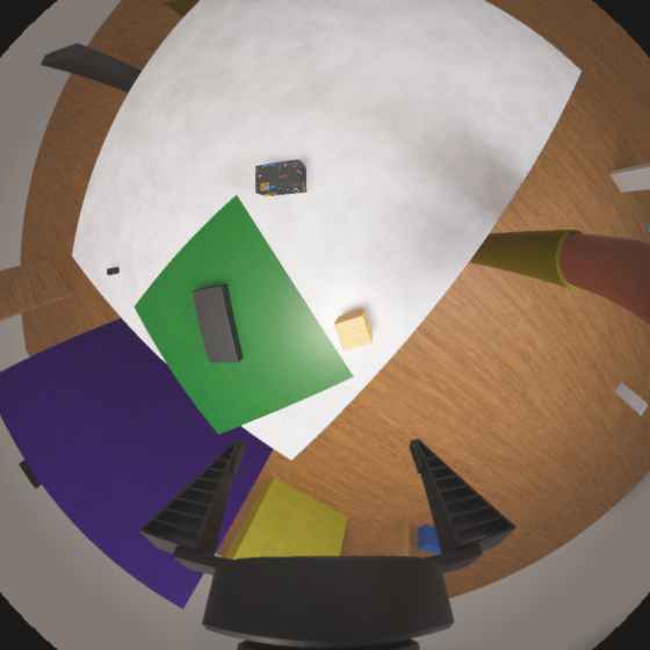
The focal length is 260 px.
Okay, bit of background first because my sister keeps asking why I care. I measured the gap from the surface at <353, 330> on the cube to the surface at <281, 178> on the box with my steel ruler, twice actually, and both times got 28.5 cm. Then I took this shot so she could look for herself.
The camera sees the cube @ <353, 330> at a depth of 43.6 cm.
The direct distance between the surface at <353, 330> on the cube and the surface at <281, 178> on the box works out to 28.5 cm.
